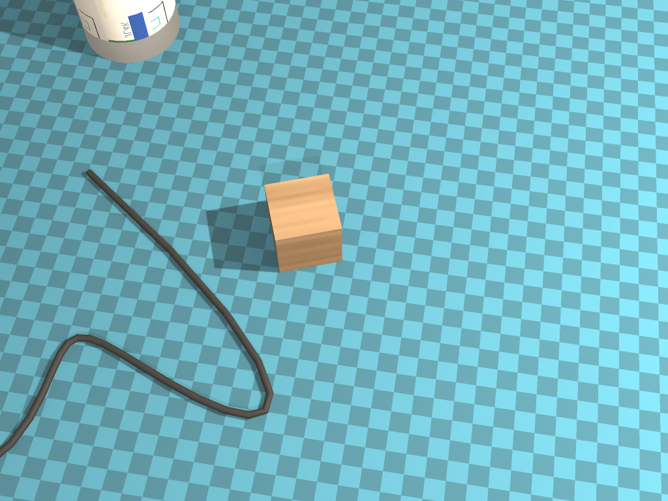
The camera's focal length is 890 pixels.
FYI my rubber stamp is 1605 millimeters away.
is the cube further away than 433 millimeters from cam no
